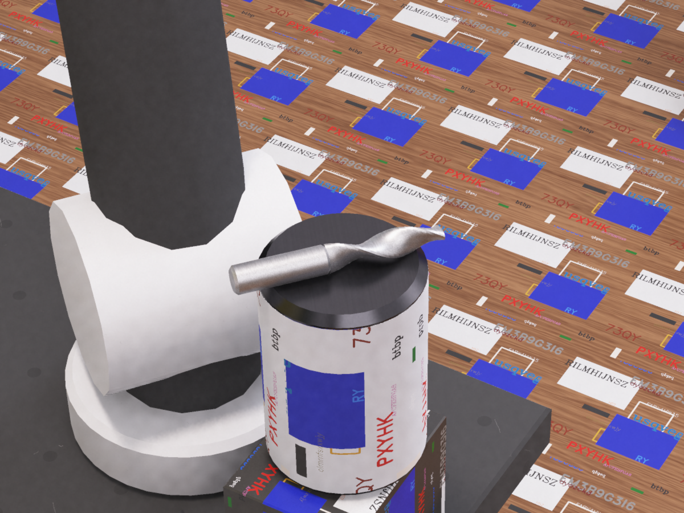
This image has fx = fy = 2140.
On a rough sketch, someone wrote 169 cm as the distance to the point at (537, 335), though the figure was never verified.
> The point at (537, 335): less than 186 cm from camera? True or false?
false
